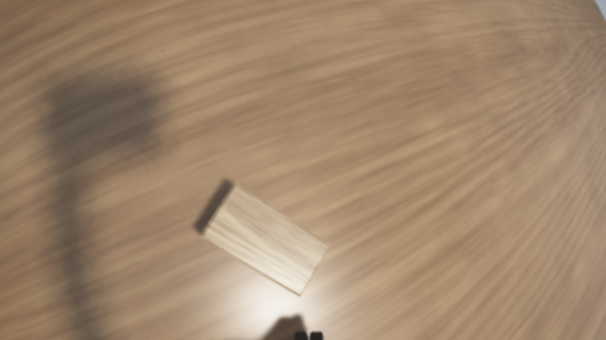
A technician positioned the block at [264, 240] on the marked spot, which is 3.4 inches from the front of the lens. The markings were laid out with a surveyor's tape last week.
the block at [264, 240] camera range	3.4 inches
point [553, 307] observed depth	5.6 inches
